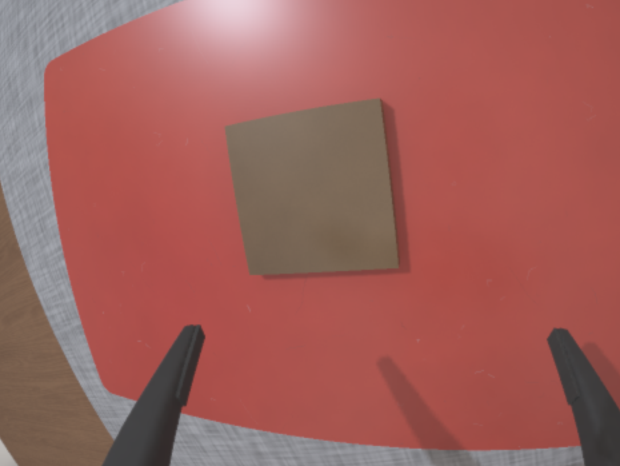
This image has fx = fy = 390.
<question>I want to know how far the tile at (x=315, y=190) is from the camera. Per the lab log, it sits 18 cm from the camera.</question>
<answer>18 cm</answer>
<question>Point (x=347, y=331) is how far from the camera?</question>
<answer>20.1 cm</answer>
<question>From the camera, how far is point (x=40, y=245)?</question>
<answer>27.4 cm</answer>
